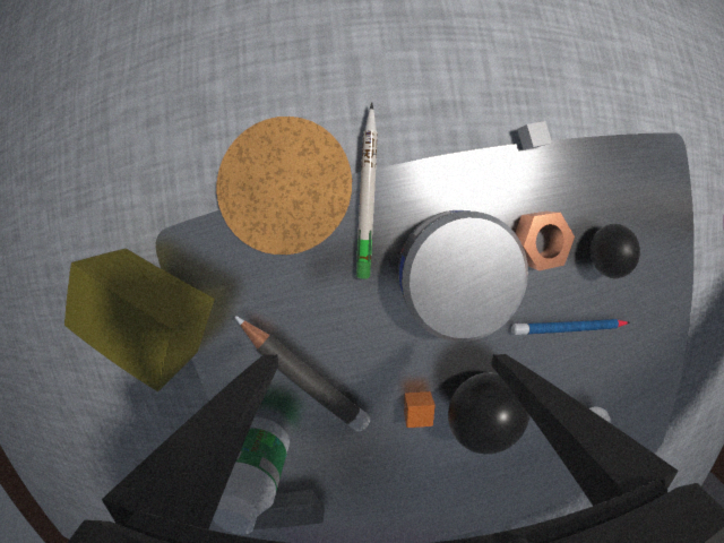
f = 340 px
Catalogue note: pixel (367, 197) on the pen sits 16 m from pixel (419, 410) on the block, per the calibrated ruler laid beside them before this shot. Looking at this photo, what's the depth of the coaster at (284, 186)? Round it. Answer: approximately 22 centimetres
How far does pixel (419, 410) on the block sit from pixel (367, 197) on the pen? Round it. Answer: Roughly 16 centimetres. The 16 m figure must have the wrong number or unit.
